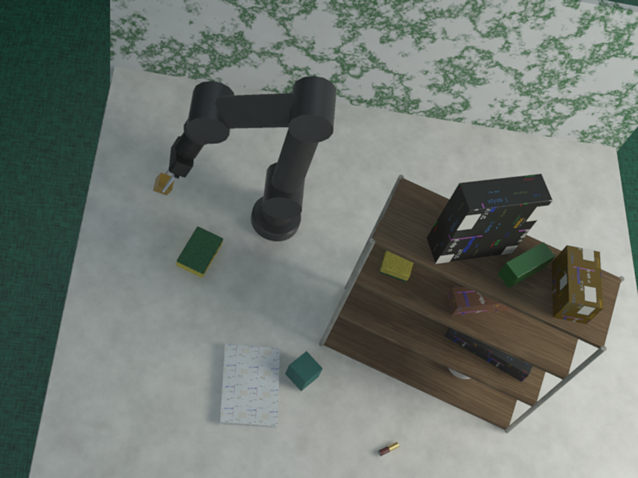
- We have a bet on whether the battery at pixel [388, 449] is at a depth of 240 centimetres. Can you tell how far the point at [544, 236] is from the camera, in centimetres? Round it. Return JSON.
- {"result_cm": 250}
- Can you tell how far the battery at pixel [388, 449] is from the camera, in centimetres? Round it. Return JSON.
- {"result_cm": 210}
